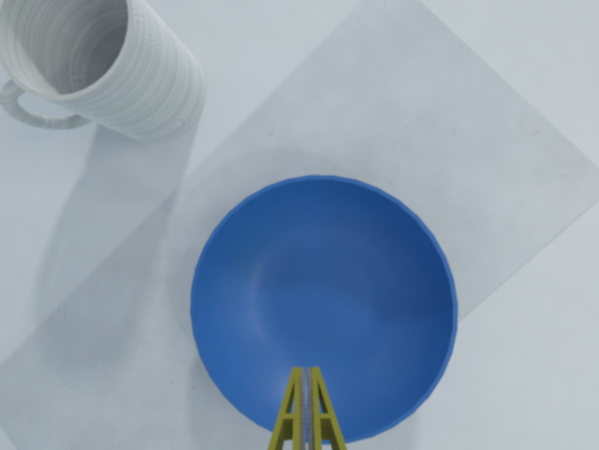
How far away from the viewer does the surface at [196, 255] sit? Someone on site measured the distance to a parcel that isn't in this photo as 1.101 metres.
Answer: Approximately 0.306 metres
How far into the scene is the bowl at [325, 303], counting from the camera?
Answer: Approximately 0.287 metres
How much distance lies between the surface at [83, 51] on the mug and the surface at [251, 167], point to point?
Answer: Approximately 0.153 metres
